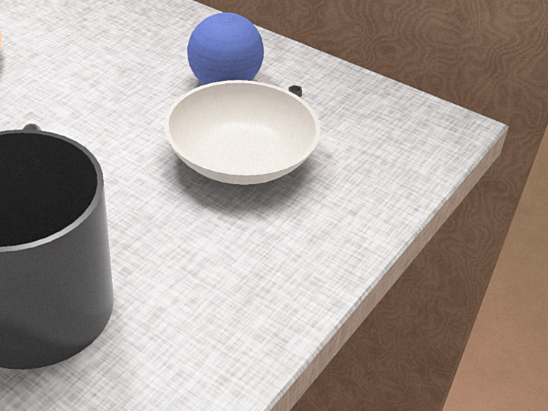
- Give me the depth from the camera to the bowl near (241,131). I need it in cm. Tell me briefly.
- The bowl near (241,131) sits about 58 cm away.
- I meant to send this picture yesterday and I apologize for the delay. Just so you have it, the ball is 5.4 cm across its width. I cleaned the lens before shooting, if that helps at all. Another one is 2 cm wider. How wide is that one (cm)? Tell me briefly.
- Going by the figure you gave, it's 7.4 cm.
